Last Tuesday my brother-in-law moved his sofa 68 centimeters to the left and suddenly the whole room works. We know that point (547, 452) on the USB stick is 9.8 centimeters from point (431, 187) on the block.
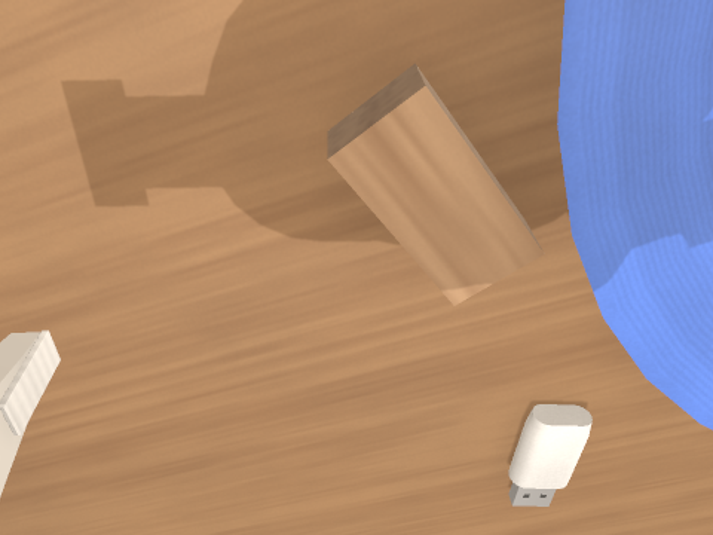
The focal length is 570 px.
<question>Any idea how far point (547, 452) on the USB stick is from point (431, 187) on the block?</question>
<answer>9.8 centimeters</answer>
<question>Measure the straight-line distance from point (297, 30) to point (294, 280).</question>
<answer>5.8 centimeters</answer>
